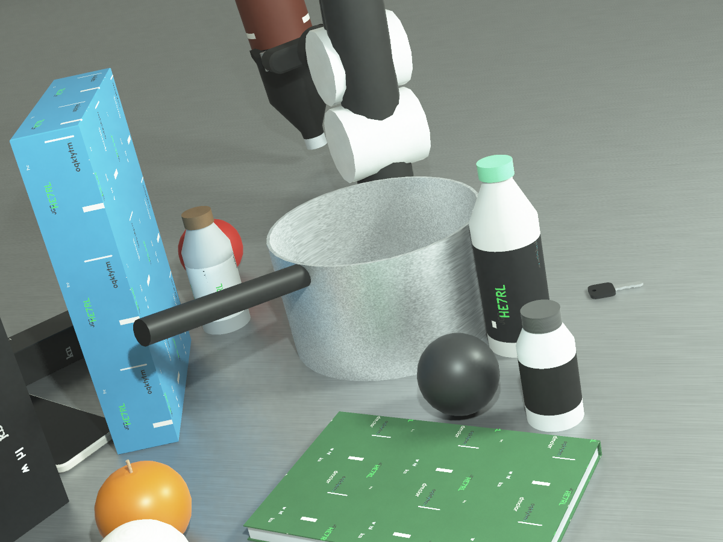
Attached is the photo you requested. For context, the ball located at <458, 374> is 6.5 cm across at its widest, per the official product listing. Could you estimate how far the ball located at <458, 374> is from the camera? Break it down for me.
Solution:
Actual size = 6.5 cm (as stated)
Edge pixels: (417, 374), (499, 374)
Size in the image = 499 - 417 = 82 px
Focal length ~ 1080 px
Depth = focal length * actual size / size in the image = 1080 * 6.5 / 82 = 85.6 cm
